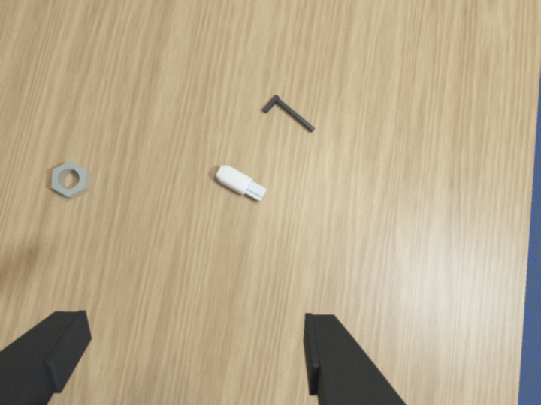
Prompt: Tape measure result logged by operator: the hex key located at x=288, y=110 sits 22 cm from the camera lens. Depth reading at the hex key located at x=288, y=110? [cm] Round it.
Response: It's 22 cm away.

